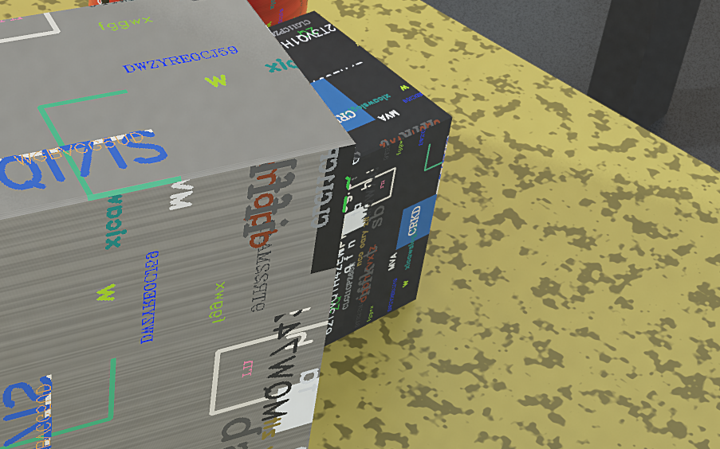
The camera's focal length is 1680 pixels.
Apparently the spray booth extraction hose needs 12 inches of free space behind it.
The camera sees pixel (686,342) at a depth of 22.3 inches.
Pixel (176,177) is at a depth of 12.7 inches.
